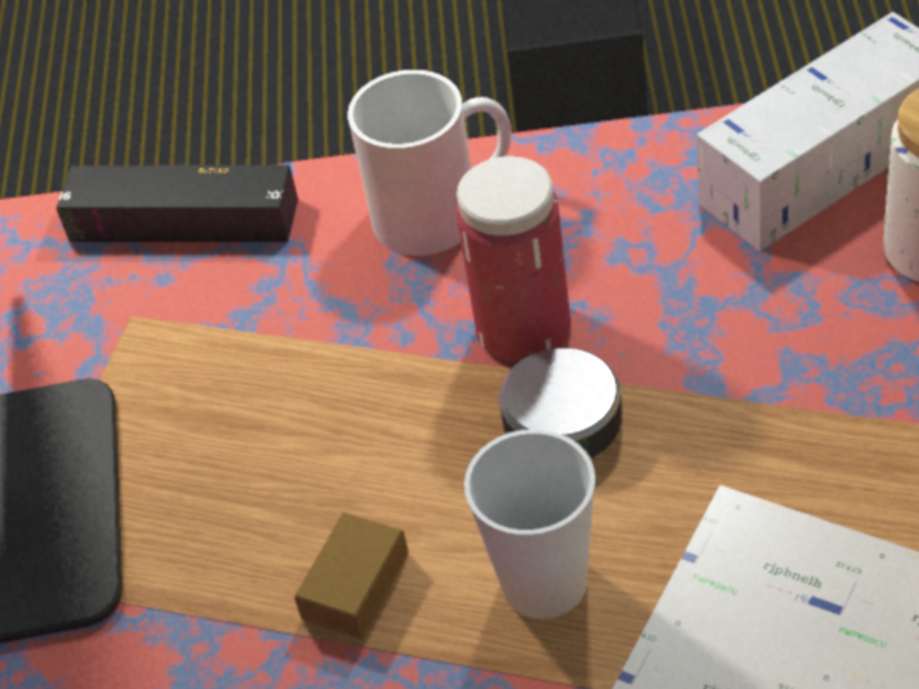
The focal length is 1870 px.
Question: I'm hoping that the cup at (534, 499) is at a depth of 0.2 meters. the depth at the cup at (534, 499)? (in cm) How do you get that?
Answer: Actual size ≈ 12.5 cm
Endpoints: (529, 430), (529, 615)
Size in the image = 615 - 430 = 185 px
Depth = focal length * actual size / size in the image = 1870 * 12.5 / 185 = 126.4 cm
